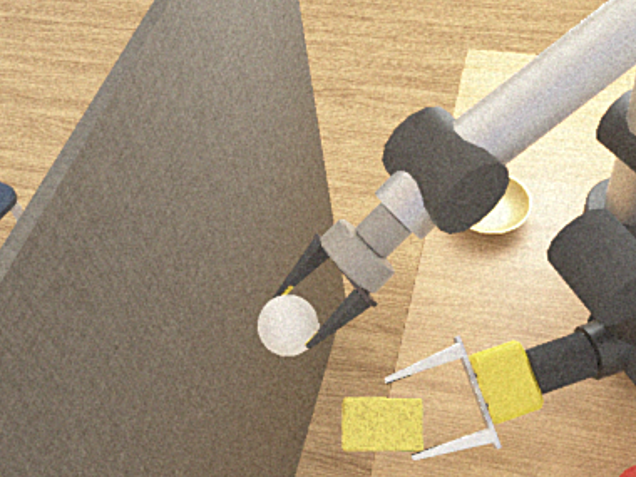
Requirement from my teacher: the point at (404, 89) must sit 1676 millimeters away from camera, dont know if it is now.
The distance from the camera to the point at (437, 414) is 1007 millimeters.
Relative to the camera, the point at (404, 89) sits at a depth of 2740 millimeters.
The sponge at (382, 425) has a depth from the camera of 865 millimeters.
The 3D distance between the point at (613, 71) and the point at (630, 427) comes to 442 millimeters.
